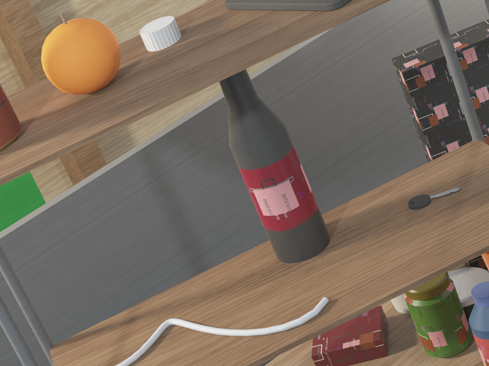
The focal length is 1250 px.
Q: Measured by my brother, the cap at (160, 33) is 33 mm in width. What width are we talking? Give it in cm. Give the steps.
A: True size ~ 3.3 cm (from the question)
No estimate is needed, so the answer is 3.3 cm.
